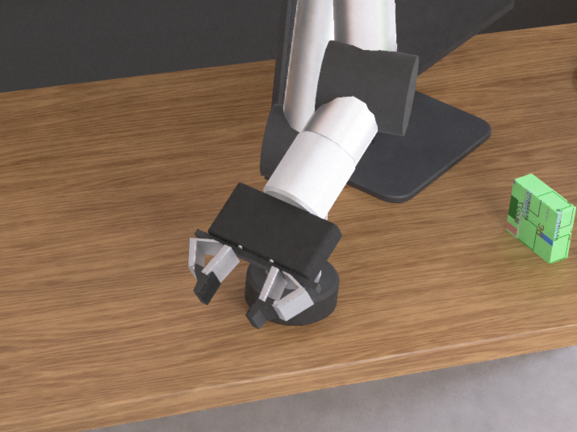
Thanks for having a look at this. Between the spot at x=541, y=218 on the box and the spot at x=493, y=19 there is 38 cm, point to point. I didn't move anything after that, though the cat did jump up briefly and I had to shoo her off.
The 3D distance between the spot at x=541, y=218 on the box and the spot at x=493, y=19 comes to 38 cm.
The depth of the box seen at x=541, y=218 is 281 cm.
